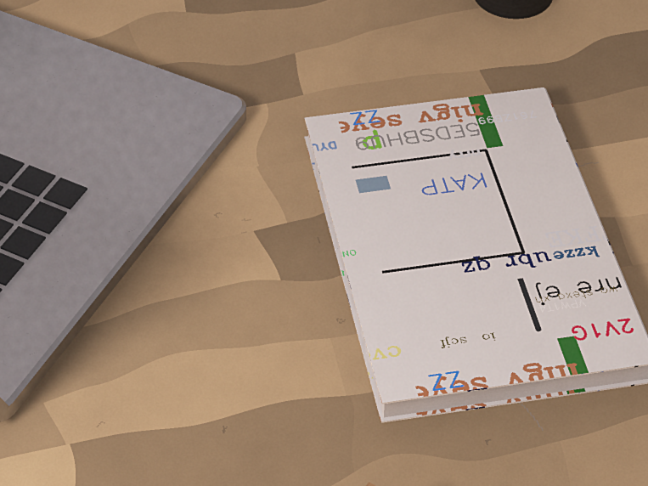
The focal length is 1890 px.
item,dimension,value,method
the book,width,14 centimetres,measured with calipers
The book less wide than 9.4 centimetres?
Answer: No.
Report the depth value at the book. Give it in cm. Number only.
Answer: 96.4
